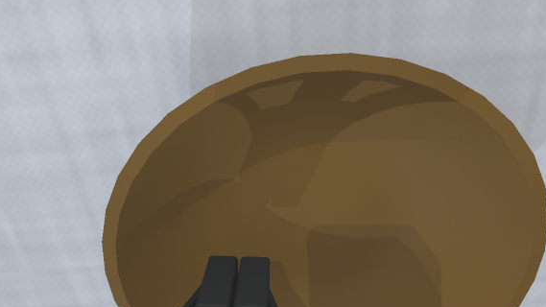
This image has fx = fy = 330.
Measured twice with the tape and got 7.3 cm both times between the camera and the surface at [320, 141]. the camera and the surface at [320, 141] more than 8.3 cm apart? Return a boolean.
false

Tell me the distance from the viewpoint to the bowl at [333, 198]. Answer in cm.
7.9

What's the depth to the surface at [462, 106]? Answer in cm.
5.2

